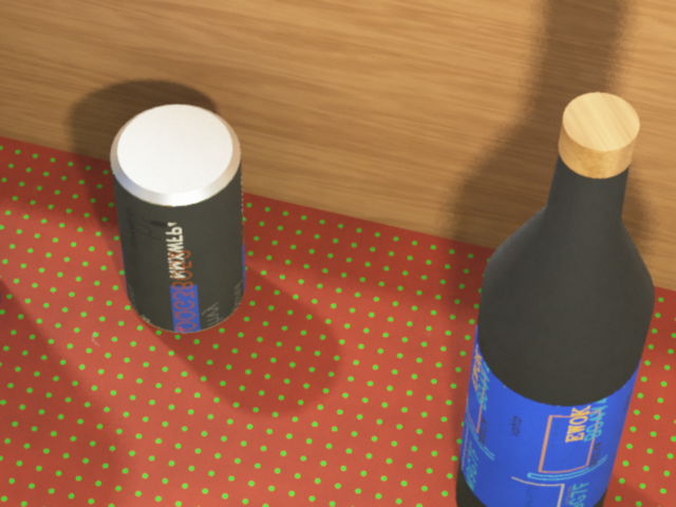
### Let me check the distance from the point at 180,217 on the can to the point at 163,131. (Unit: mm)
About 47 millimeters.

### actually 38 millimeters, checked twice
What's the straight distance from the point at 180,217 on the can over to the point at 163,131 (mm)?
38 millimeters.

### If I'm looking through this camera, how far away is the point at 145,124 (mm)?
About 795 millimeters.

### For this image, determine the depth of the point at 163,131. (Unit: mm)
About 793 millimeters.

